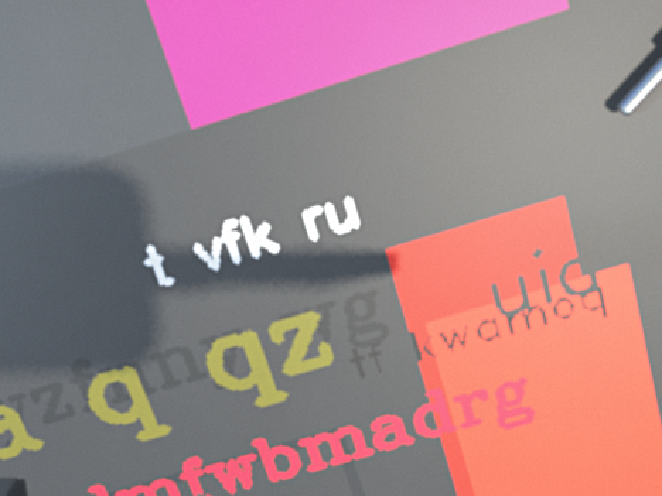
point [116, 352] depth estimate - 19.3 cm.
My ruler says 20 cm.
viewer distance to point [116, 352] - 20 cm.
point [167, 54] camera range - 17.8 cm.
